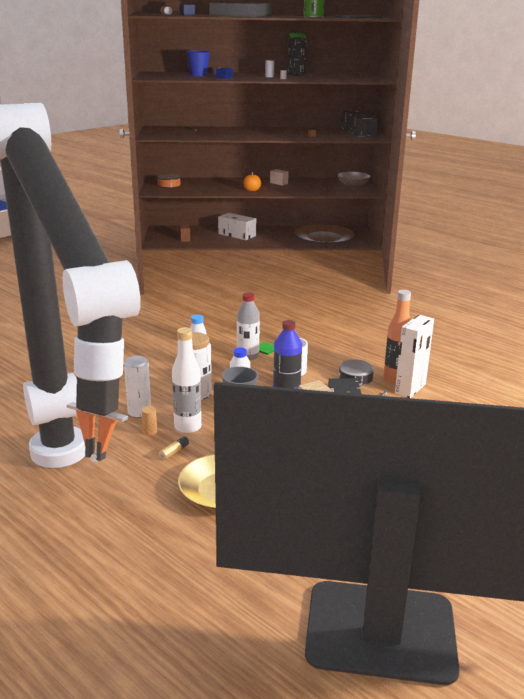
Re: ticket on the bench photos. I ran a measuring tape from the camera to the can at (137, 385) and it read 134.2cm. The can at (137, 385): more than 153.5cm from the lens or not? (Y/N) N
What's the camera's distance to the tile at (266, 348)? 163.8cm
